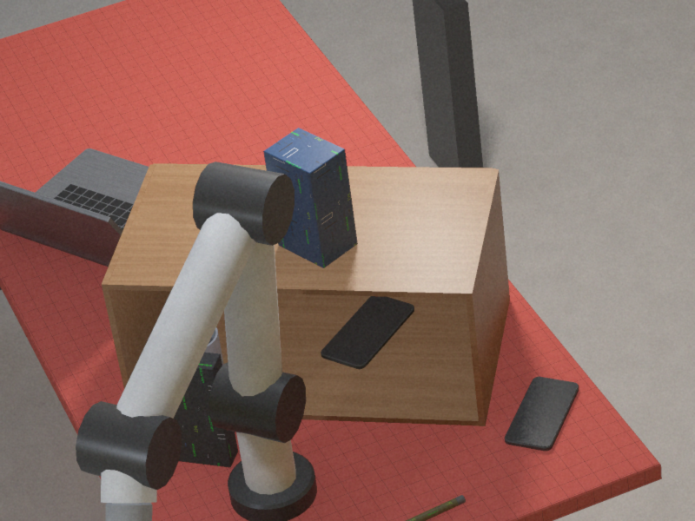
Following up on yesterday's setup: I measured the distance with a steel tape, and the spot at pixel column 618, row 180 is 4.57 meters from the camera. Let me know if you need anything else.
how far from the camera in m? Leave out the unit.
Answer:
4.57
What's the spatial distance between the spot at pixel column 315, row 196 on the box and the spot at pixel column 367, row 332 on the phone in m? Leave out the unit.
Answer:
0.34
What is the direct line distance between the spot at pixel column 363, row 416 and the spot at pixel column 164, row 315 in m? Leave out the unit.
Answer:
0.46
